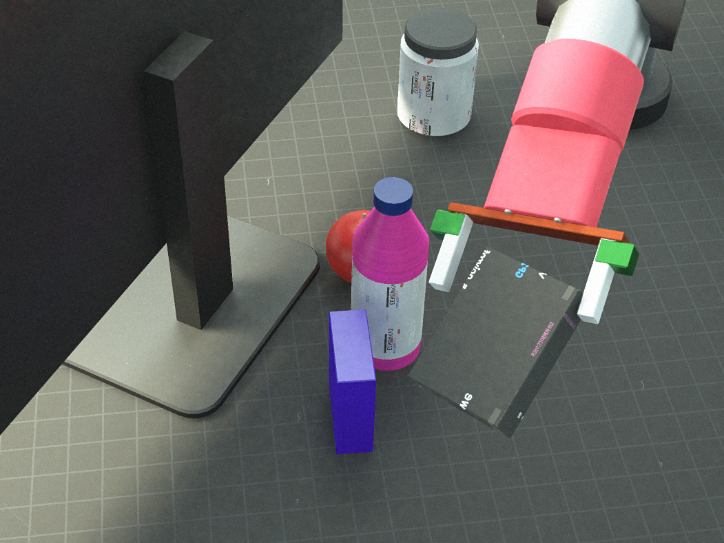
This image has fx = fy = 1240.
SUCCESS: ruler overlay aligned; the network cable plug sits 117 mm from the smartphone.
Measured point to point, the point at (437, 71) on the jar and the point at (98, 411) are 466 mm apart.
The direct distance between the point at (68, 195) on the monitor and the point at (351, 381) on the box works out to 251 mm.
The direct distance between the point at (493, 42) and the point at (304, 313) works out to 457 mm.
